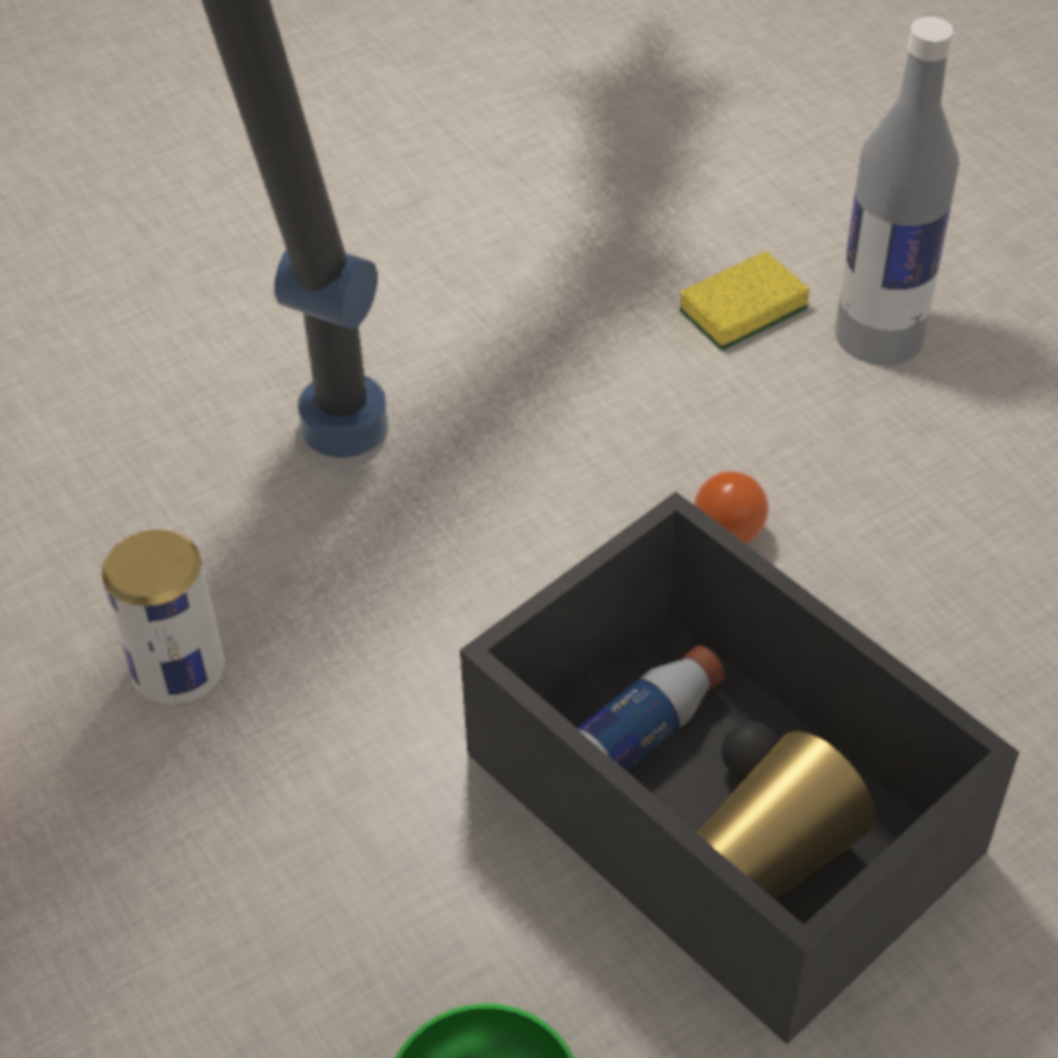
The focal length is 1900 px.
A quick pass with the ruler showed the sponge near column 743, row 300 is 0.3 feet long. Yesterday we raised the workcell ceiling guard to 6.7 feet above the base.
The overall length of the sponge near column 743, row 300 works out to 0.3 feet.
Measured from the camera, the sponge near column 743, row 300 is 4.8 feet away.
